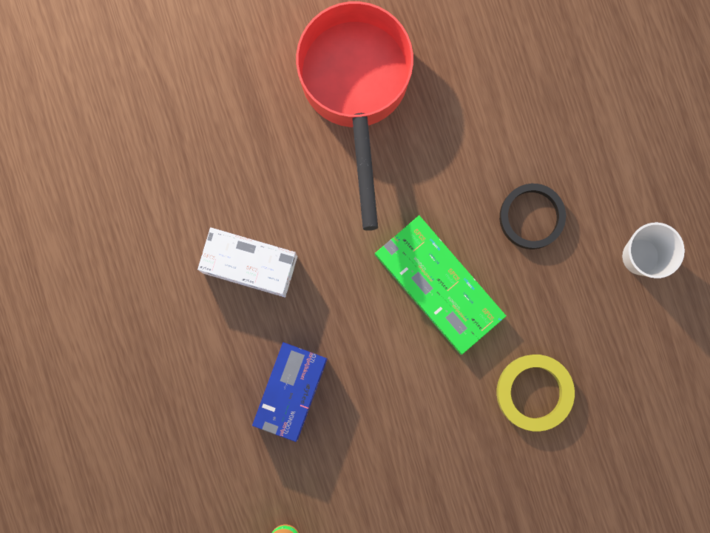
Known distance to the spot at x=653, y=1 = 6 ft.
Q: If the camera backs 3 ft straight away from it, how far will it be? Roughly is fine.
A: 9 ft
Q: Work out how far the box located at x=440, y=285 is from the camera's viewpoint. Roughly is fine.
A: 6 ft
